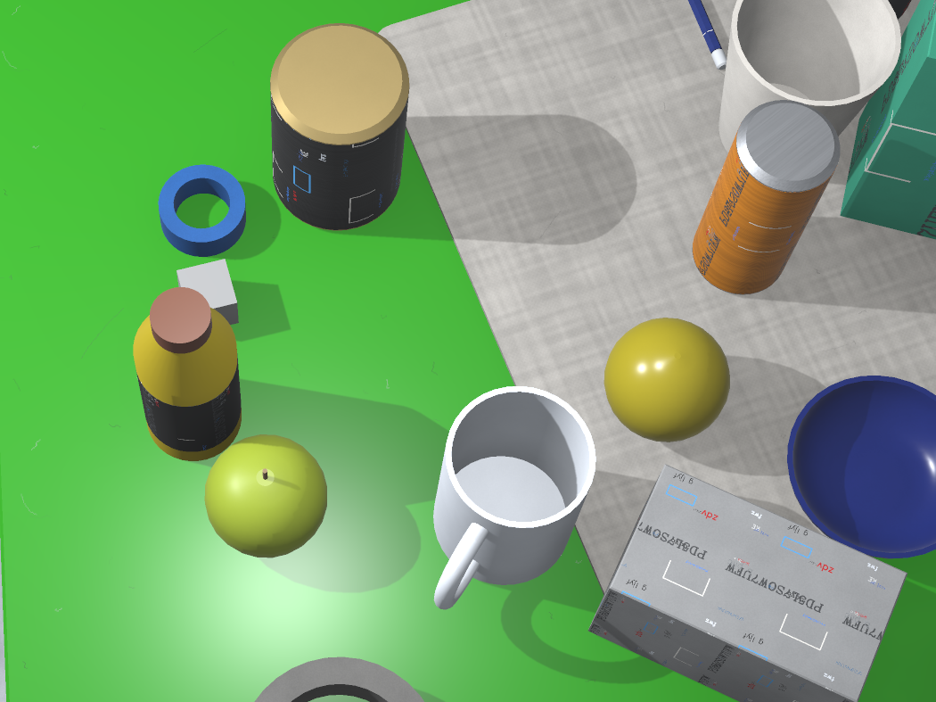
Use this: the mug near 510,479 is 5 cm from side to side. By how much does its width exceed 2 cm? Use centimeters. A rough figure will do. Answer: 3 cm
